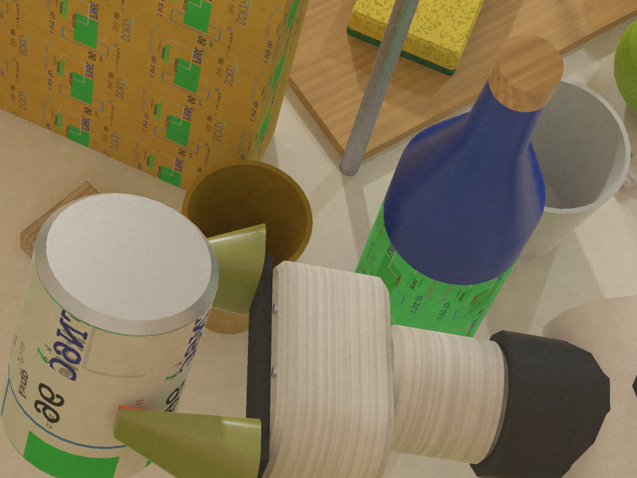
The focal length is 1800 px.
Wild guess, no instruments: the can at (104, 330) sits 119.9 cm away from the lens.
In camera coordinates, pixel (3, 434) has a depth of 99.3 cm.
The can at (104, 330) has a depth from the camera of 68.7 cm.
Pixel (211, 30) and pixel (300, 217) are 11.9 cm apart.
